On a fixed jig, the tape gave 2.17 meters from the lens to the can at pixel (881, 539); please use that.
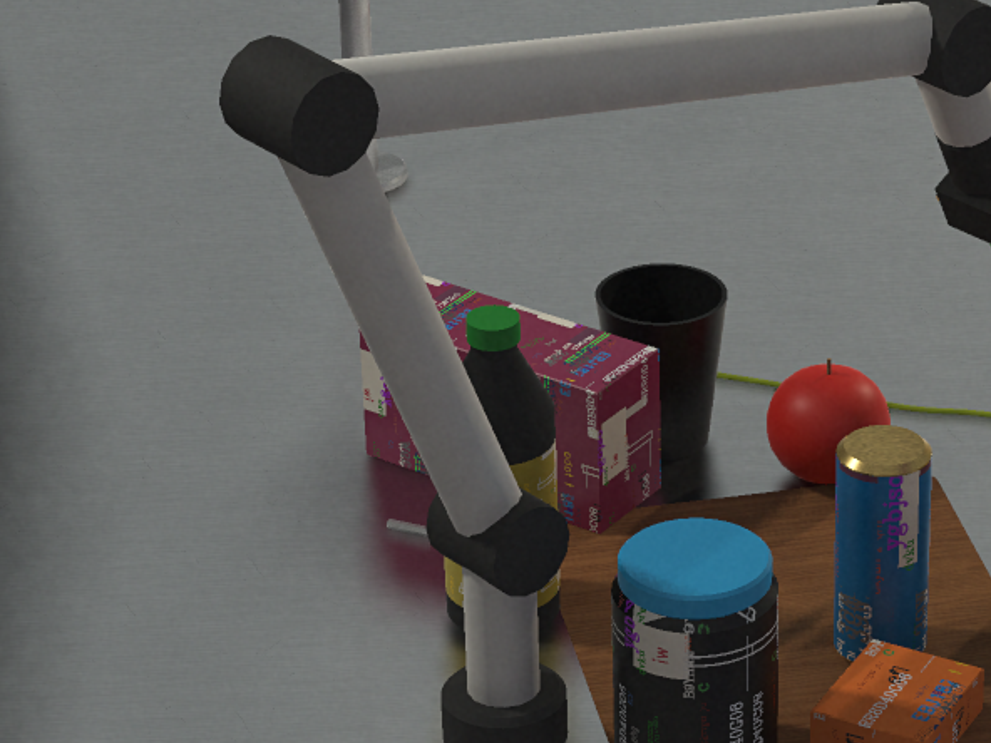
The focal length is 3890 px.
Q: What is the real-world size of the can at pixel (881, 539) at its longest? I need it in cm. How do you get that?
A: Depth ≈ 217.0 cm (given)
Endpoints: (881, 640), (884, 426)
Size in the image = sqrt((884 - 881)^2 + (640 - 426)^2) = 214 px
Real size = depth * size in the image / focal length = 217.0 * 214 / 3890 = 11.9 cm
